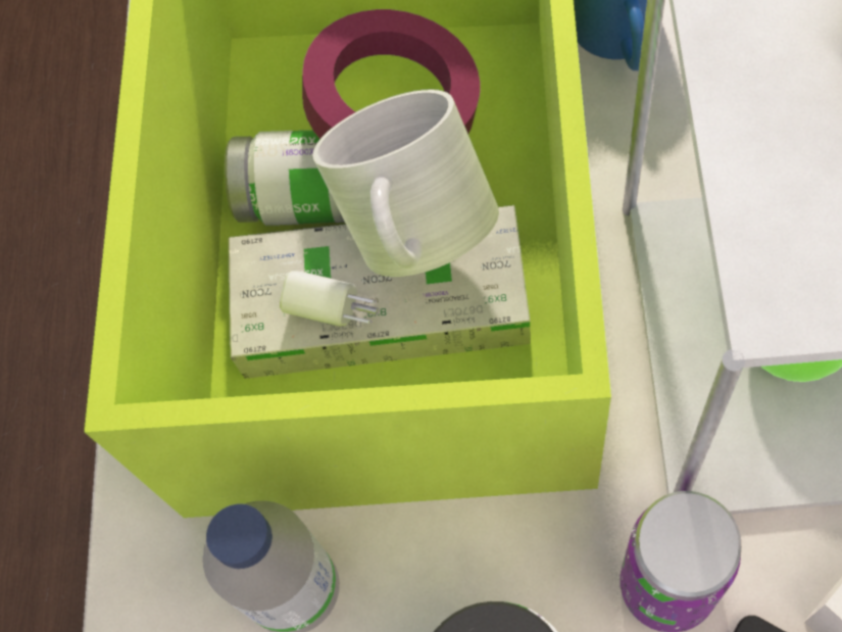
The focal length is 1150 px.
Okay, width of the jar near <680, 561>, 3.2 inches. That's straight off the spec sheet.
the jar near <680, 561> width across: 3.2 inches
